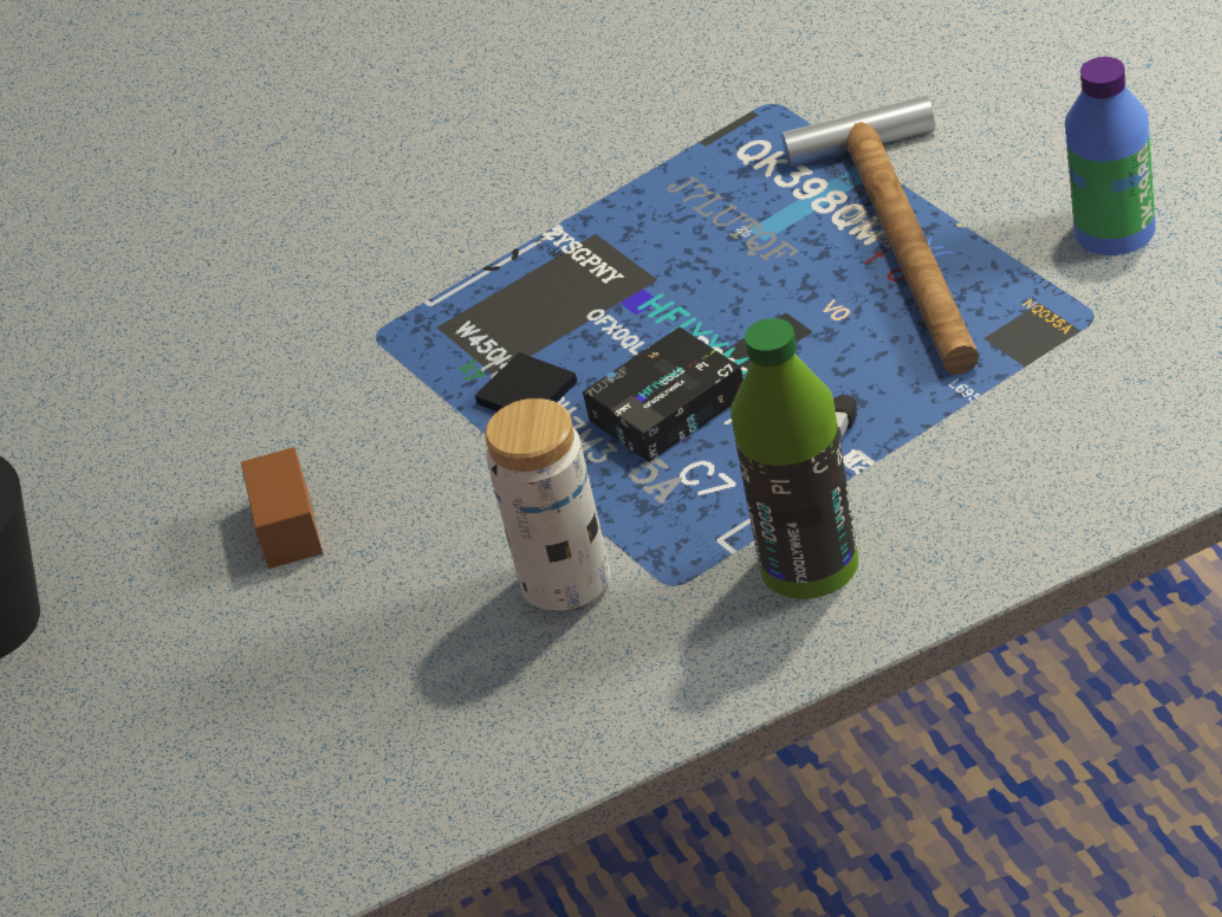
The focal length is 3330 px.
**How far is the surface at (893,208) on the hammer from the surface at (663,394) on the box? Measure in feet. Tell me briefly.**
Around 0.8 ft, point to point.

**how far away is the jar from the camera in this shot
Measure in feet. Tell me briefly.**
Close to 6.9 ft.

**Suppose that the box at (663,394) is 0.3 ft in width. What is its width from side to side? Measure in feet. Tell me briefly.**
0.3 ft wide.

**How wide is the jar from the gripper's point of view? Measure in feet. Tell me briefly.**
0.2 ft wide.

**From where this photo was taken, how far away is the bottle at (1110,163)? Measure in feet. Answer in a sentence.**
The depth is 7.1 ft.

